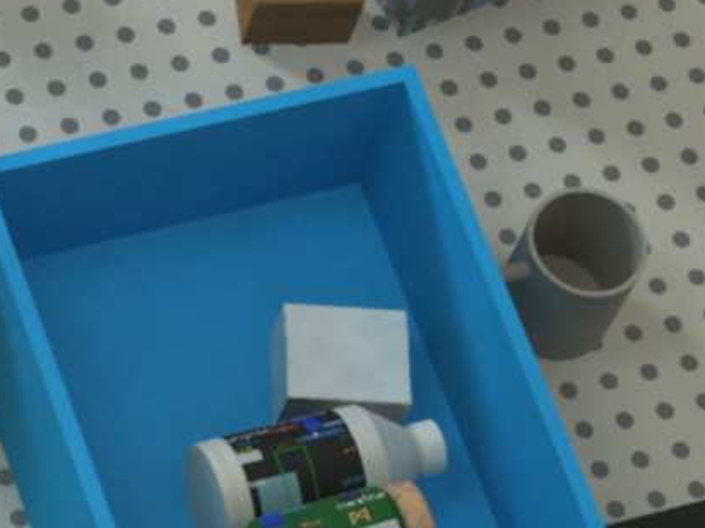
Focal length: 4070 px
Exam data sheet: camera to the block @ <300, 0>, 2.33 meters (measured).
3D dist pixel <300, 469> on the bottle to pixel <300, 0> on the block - 0.31 meters
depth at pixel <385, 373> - 2.23 meters
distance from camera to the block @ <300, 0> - 2.33 meters
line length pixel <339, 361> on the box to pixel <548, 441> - 0.14 meters
